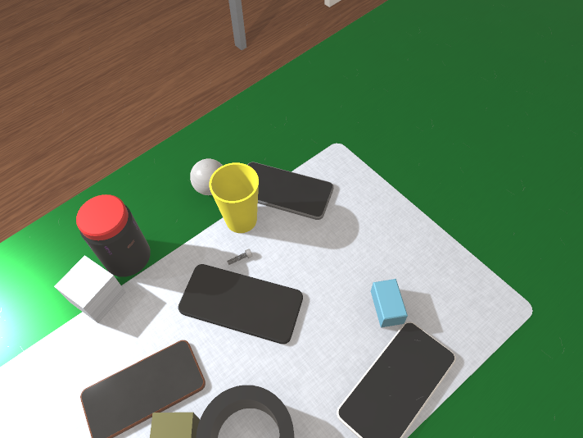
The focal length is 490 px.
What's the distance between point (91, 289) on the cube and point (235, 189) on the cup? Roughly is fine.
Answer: About 0.24 meters
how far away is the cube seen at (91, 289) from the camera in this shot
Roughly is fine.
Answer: About 0.63 meters
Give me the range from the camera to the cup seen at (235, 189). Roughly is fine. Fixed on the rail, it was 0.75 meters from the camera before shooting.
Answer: 0.75 meters
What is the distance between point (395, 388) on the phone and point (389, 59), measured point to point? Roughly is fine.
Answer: About 0.63 meters
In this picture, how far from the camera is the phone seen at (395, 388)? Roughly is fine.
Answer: About 0.63 meters
